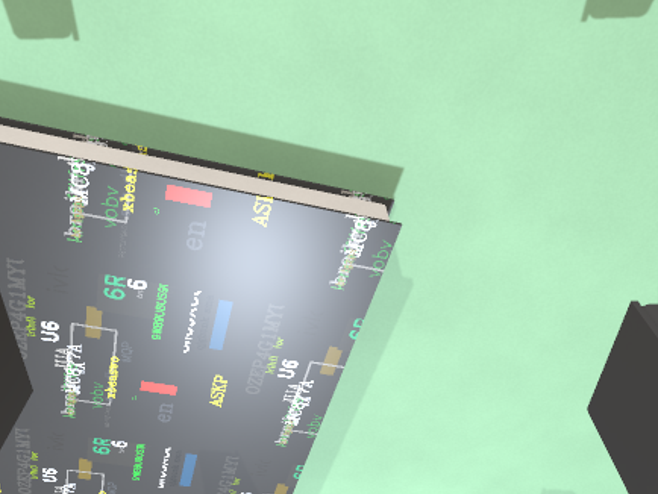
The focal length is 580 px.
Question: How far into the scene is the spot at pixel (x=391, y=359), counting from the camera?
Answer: 7.1 inches.

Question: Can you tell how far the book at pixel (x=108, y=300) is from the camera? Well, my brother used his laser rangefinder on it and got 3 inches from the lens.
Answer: 3 inches.

